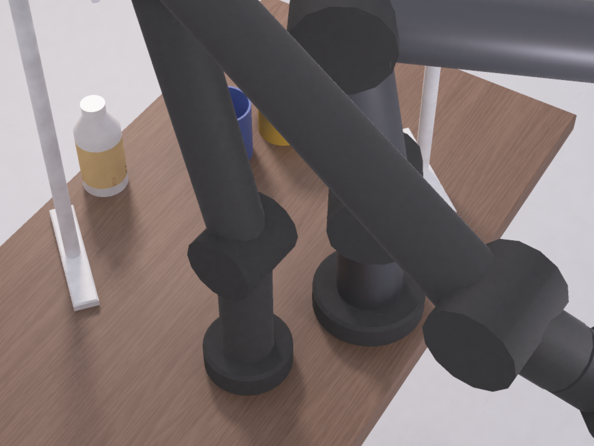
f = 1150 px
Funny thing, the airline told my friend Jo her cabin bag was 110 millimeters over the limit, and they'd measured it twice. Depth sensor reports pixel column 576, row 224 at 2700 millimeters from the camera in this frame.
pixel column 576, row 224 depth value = 2700 millimeters
